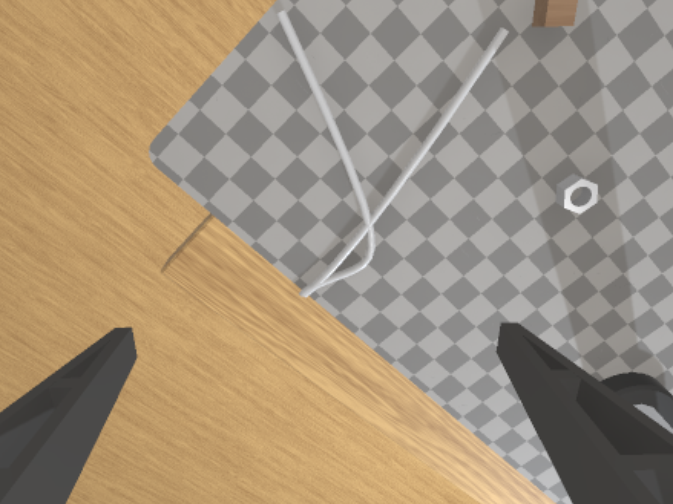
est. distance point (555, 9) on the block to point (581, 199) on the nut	14.8 cm
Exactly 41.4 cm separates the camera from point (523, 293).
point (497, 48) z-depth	31.6 cm
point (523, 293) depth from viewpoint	41.4 cm
